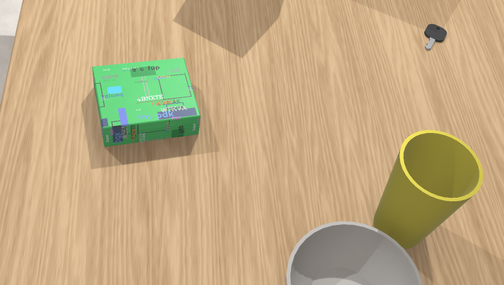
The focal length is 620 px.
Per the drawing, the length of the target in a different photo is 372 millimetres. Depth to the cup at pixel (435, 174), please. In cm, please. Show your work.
True size ≈ 10.1 cm
Endpoints: (390, 236), (460, 139)
Apparent size = √((460 − 390)² + (236 − 139)²) = 120 px
Depth = focal length × true size ÷ apparent size = 620 × 10.1 ÷ 120 = 52.2 cm
